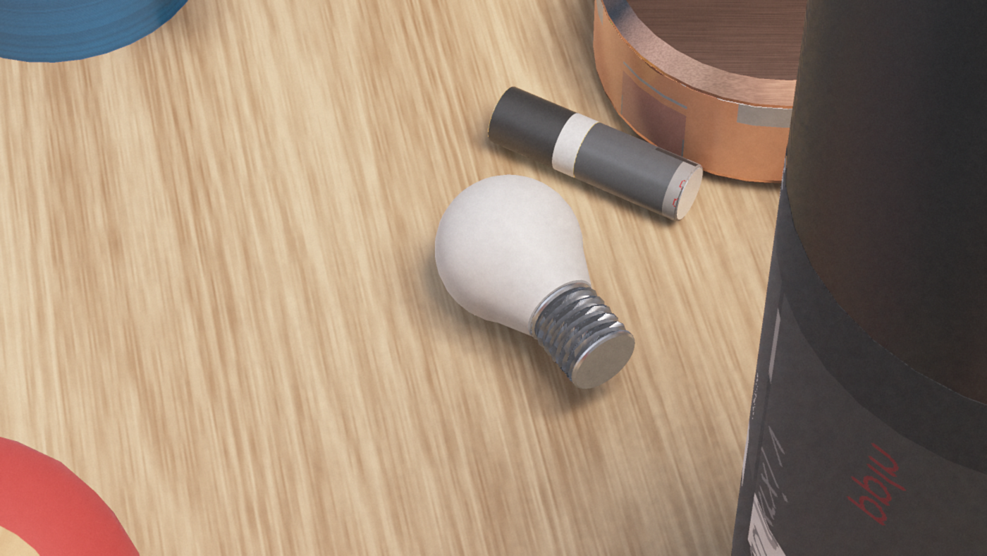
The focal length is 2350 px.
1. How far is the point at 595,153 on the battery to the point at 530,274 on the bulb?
2 inches
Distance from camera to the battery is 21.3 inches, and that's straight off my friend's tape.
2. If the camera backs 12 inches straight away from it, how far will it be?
33.3 inches
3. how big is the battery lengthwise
2 inches
